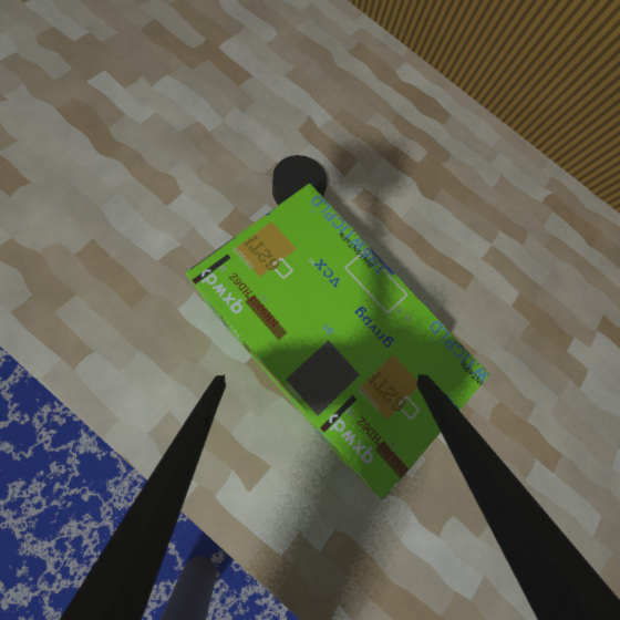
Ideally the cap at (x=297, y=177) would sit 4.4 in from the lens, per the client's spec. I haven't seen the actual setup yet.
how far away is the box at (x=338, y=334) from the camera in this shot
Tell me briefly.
About 8.1 in.
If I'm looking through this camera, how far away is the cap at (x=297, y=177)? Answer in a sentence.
I'd estimate 11.9 in.
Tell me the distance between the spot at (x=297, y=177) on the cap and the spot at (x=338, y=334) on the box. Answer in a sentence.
They're about 6.9 in apart.
